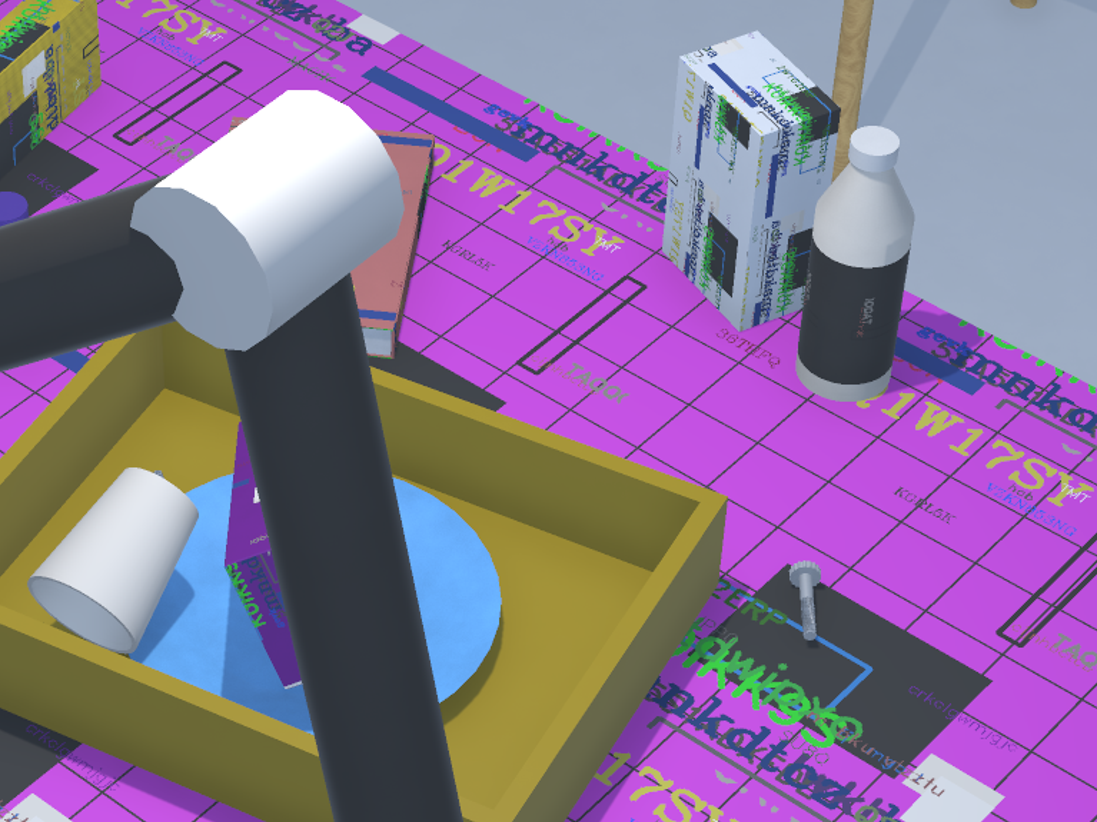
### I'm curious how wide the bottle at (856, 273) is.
0.06 m

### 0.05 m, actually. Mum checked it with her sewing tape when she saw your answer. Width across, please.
0.05 m

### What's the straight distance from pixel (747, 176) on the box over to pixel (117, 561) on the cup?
0.42 m

